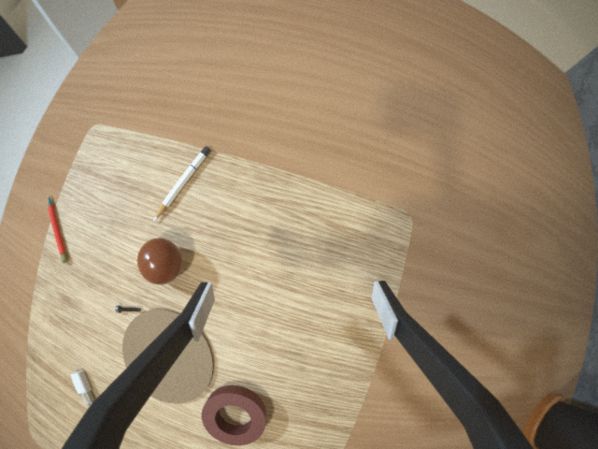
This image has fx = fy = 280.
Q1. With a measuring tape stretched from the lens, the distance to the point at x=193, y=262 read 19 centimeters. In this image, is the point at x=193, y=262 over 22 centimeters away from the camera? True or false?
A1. false

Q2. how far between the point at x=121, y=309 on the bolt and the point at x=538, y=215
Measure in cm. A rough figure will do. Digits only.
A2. 41

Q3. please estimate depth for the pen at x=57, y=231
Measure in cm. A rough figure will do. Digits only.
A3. 18

